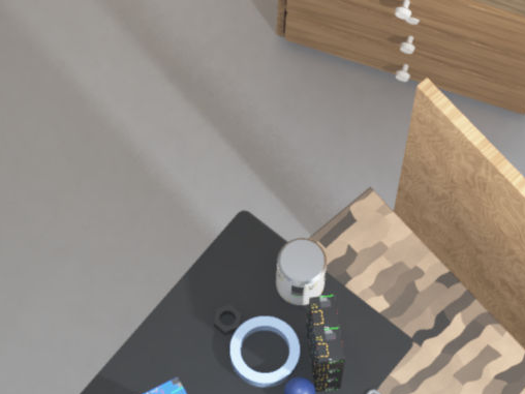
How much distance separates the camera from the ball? 393 cm
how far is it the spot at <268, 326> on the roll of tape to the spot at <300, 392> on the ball 12 cm
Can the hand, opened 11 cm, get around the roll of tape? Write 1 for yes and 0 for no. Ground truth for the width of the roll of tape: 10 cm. 1
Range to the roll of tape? 386 cm
